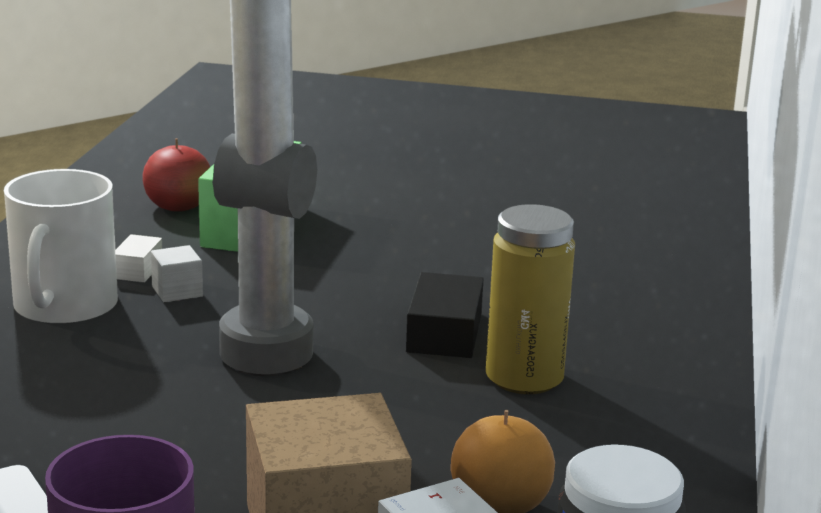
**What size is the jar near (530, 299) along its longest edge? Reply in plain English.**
It's 5.9 in long.

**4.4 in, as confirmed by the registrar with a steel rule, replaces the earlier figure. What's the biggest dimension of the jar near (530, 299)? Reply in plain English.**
The stated value is 4.4 in.

